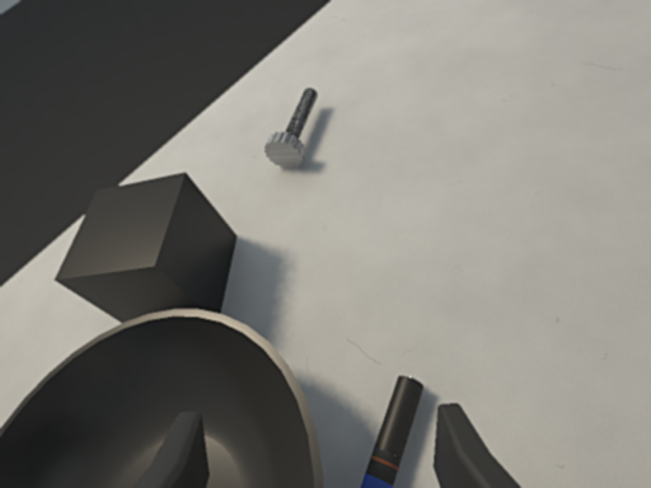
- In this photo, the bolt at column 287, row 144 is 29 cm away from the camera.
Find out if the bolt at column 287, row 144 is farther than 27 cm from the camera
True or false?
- true
